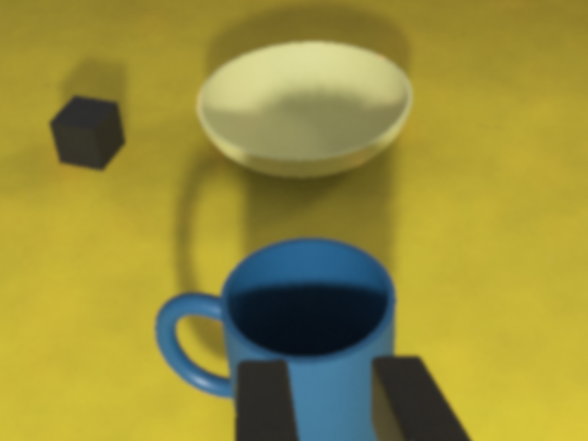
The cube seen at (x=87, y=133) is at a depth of 578 millimetres.
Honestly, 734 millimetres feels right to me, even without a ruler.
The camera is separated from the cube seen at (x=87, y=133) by 578 millimetres.
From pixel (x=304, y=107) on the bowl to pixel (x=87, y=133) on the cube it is 149 millimetres.
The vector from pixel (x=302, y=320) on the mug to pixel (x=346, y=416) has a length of 68 millimetres.
